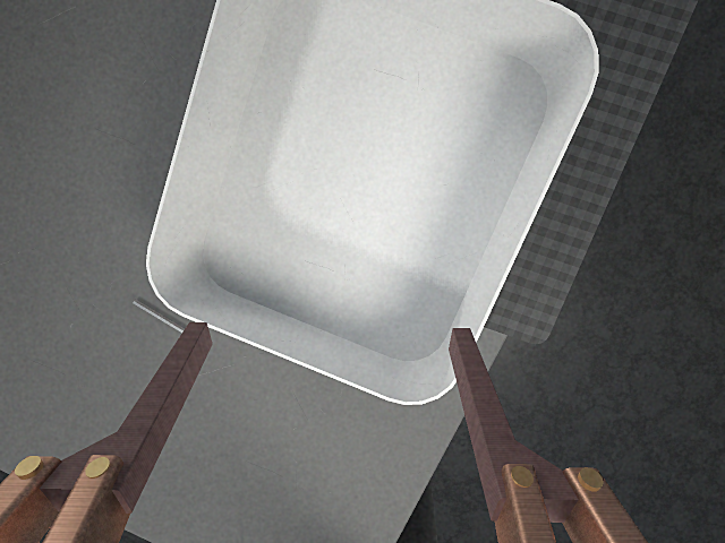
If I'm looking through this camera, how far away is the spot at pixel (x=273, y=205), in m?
0.344 meters

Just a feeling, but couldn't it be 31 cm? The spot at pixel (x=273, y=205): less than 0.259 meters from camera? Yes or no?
no

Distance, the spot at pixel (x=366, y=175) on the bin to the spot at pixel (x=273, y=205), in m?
0.087 meters

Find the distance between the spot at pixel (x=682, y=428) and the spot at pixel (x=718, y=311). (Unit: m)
0.355 meters

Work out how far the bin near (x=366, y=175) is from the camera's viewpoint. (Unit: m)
0.332 meters

